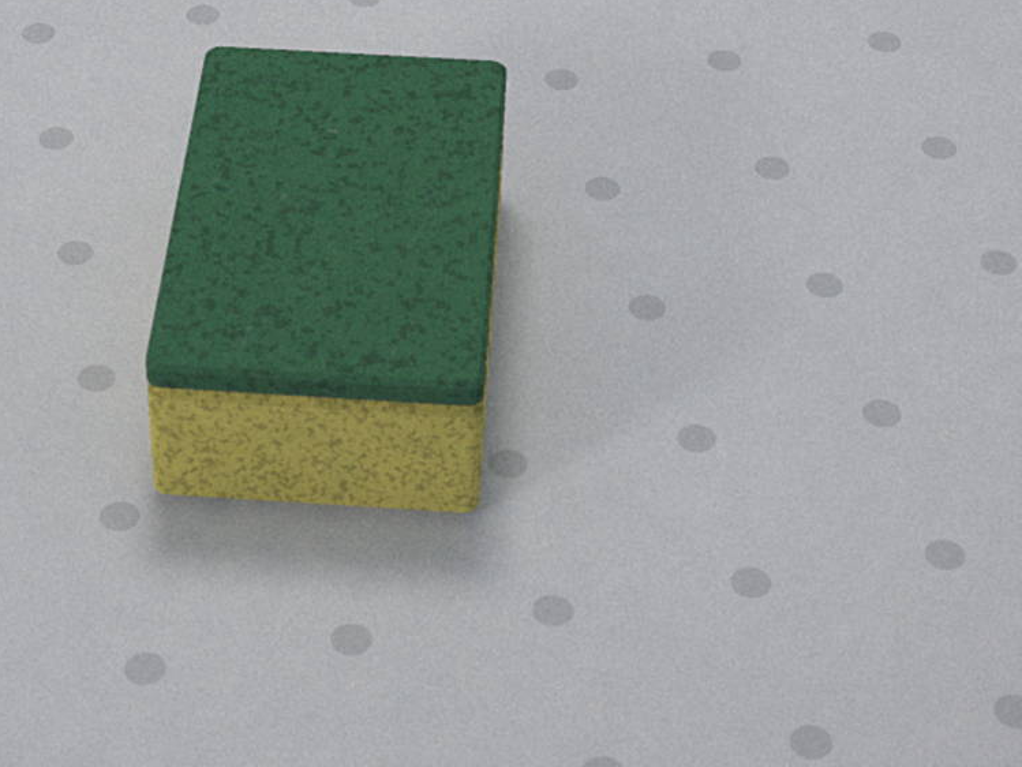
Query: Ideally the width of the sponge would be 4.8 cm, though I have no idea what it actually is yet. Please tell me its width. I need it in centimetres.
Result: 6 cm.
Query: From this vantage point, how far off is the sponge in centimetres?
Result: 51.7 cm.
